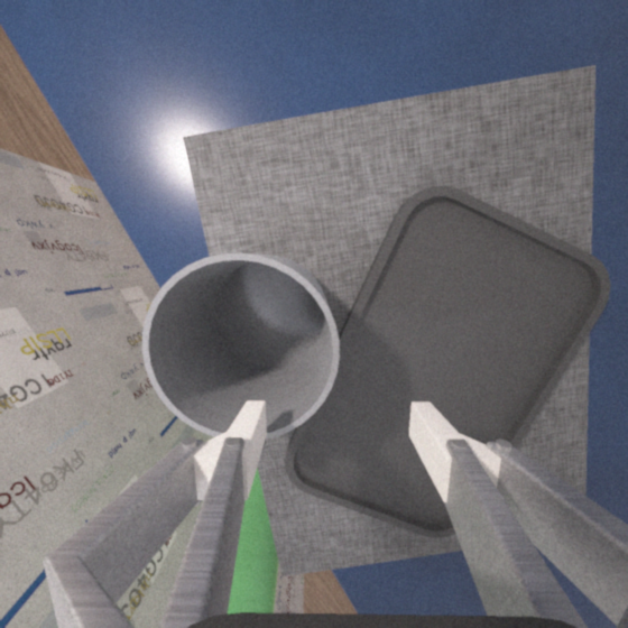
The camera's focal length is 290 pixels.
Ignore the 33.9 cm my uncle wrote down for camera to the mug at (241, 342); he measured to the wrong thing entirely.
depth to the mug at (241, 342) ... 23 cm
